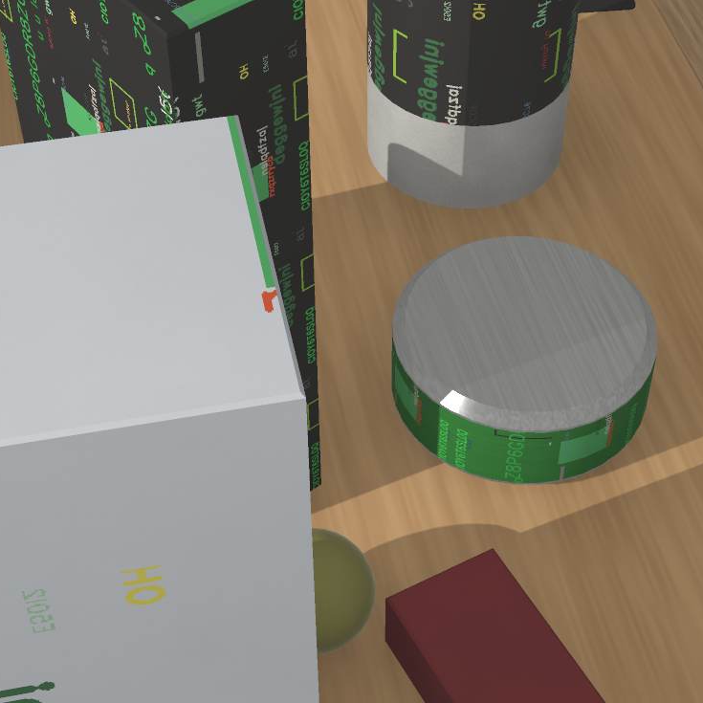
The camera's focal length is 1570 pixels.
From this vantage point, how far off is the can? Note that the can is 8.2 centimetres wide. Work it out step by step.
True size ~ 8.2 cm, as given
Edge pixels: (392, 357), (654, 363)
Size in the image = sqrt((654 - 392)**2 + (363 - 357)**2) = 262 px
Depth = focal length * true size / size in the image = 1570 * 8.2 / 262 = 49.1 cm
